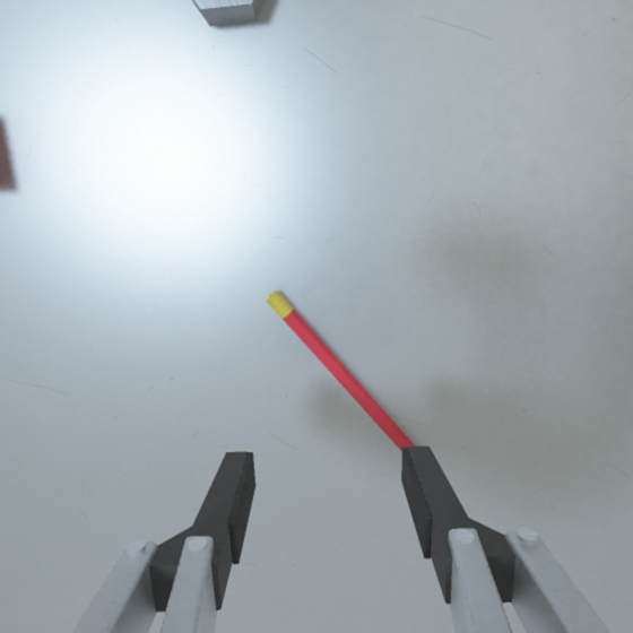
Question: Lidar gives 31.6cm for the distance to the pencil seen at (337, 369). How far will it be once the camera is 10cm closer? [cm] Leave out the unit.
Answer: 21.6

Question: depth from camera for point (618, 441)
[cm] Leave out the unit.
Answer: 34.5

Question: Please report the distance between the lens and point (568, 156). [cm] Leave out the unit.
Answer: 29.6

